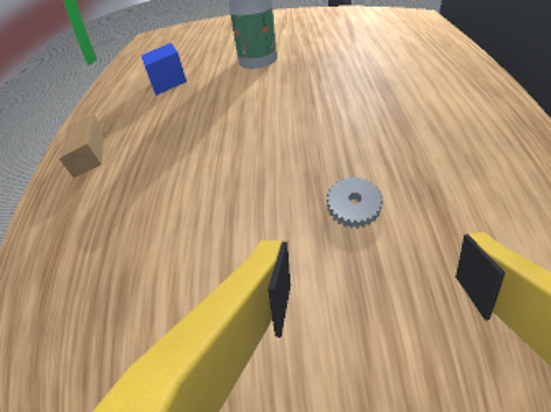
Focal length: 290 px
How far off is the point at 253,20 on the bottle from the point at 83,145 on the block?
about 0.229 meters
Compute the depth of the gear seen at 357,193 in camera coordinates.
about 0.198 meters
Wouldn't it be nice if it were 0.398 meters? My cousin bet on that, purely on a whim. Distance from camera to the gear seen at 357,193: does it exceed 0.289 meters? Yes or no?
no
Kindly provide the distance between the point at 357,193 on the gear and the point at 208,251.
about 0.113 meters
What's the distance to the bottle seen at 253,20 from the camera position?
about 0.278 meters
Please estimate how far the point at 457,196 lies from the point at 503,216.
about 0.043 meters
